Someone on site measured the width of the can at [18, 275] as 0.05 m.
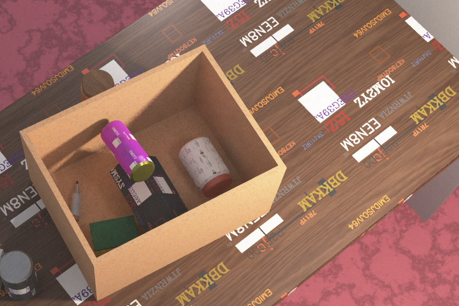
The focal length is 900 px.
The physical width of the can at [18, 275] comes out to 0.05 m.
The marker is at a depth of 1.44 m.
